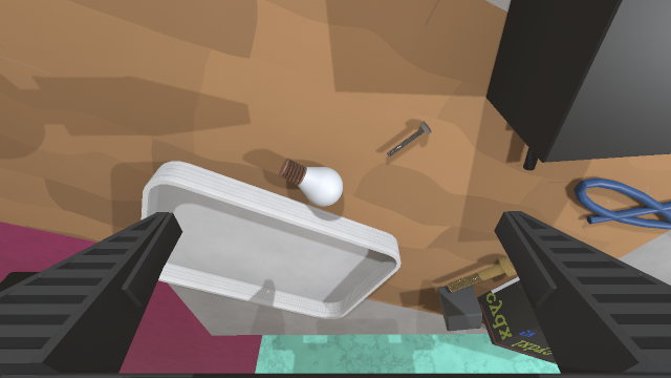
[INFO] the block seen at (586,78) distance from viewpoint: 82 millimetres
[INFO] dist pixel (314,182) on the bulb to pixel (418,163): 64 millimetres
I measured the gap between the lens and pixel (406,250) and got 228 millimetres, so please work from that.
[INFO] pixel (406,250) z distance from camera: 228 millimetres
